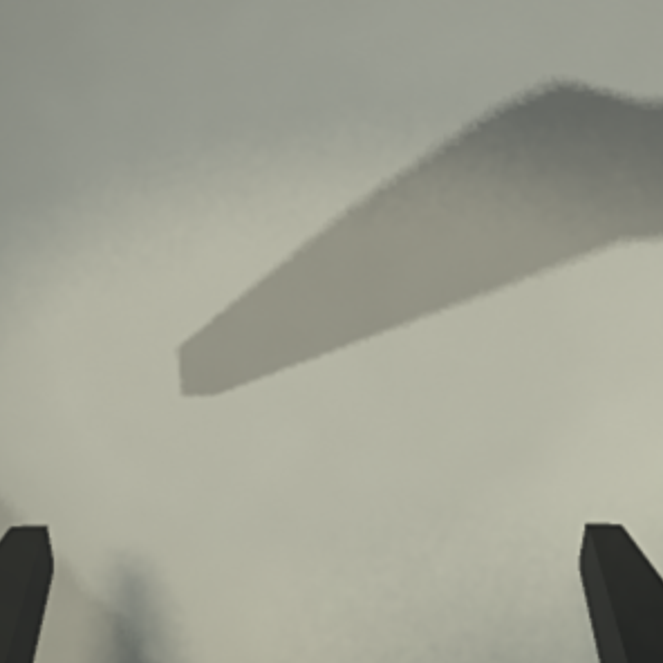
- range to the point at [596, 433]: 0.153m
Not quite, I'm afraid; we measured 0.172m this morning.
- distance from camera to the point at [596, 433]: 0.172m
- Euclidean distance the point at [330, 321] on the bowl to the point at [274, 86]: 0.036m
